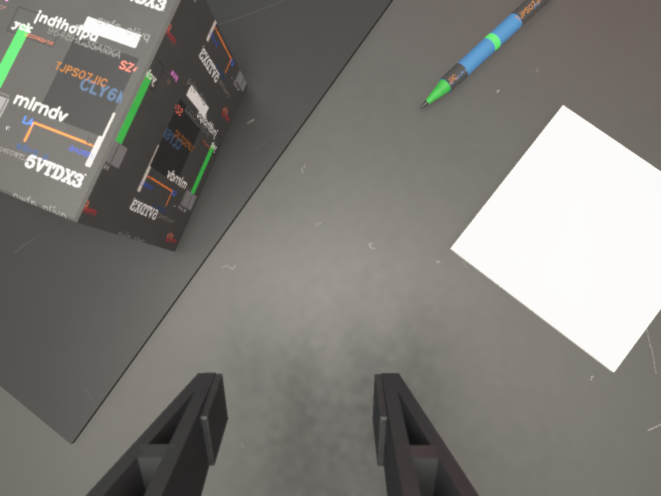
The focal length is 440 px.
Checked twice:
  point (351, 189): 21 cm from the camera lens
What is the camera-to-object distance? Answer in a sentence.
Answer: The depth is 21 cm.
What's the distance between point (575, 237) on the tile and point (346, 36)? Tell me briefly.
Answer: Straight line: 15 cm.
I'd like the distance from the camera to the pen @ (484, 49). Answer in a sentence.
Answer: The depth is 21 cm.
